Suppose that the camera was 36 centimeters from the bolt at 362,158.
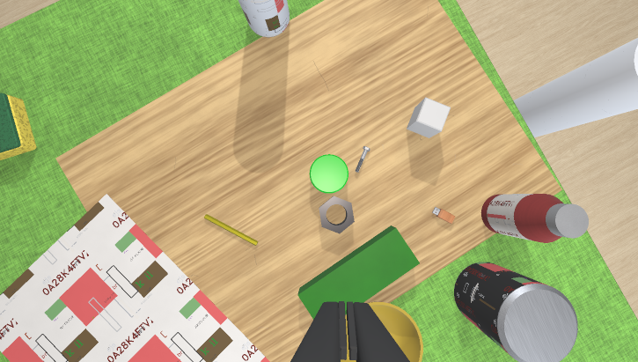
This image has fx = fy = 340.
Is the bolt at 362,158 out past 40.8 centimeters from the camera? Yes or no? No
